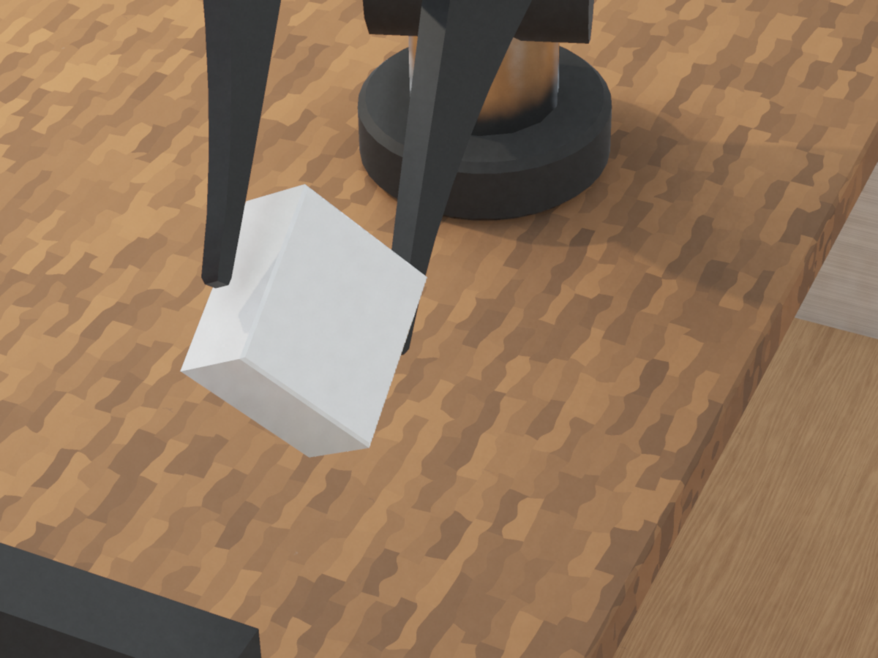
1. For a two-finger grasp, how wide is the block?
5.1 cm
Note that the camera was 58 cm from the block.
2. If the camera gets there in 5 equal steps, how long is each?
11.6 cm
